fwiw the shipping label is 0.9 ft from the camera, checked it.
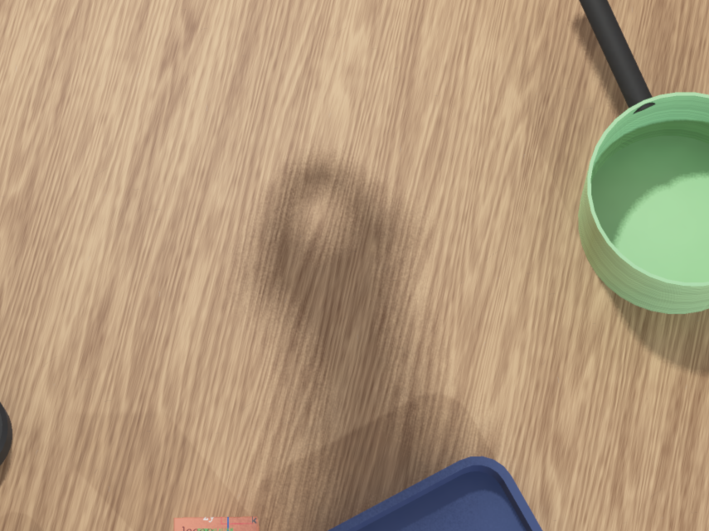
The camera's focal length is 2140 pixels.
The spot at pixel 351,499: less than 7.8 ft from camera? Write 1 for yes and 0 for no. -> 1
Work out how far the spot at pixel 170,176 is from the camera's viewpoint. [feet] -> 6.2 ft.
